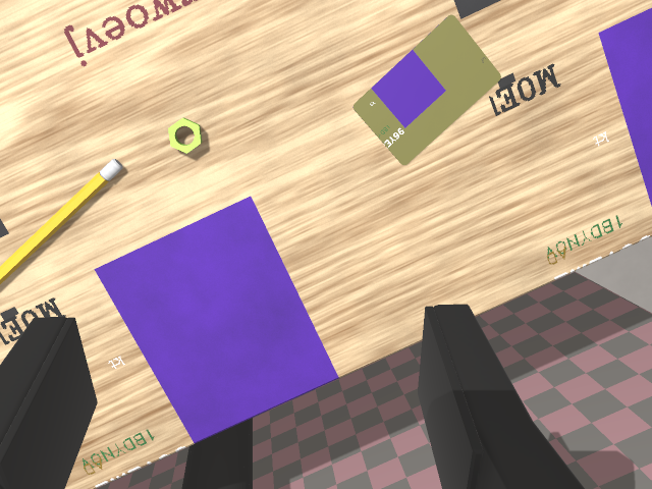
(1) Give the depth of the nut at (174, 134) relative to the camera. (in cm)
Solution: 37.8 cm.
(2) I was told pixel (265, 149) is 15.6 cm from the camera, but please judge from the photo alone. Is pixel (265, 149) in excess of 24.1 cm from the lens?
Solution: Yes.
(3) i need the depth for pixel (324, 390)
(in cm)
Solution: 112 cm.
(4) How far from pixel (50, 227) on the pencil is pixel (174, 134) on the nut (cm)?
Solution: 10.2 cm.
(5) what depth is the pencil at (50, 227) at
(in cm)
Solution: 38.4 cm.
